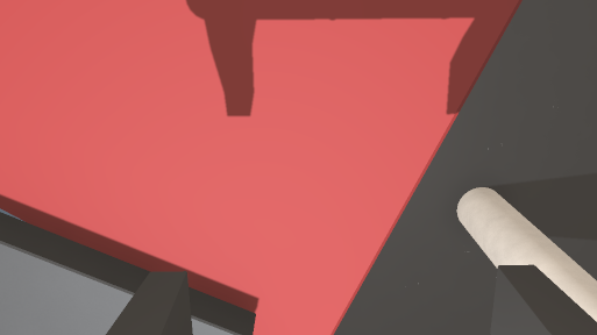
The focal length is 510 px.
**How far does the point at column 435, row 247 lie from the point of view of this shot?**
Roughly 102.3 cm.

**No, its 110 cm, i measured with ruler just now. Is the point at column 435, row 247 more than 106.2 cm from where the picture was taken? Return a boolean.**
True

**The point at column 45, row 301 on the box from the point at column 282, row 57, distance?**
Roughly 15 cm.

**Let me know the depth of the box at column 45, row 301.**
Roughly 22.8 cm.

